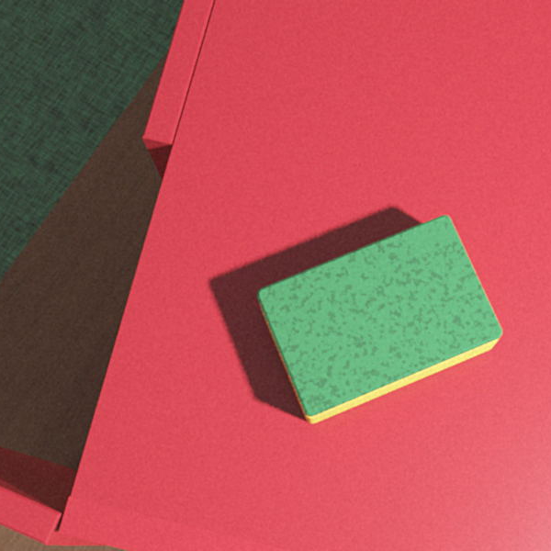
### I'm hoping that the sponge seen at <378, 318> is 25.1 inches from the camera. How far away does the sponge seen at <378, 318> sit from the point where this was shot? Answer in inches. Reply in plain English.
About 17.7 inches from the camera.

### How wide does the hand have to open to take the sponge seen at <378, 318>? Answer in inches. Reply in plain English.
Around 2.3 inches across.

